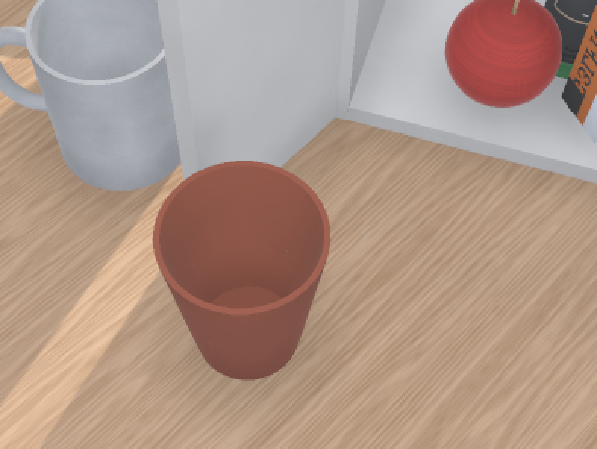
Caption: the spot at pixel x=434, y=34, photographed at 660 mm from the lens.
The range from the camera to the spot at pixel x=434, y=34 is 660 mm.
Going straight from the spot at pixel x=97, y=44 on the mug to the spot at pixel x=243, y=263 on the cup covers 170 mm.
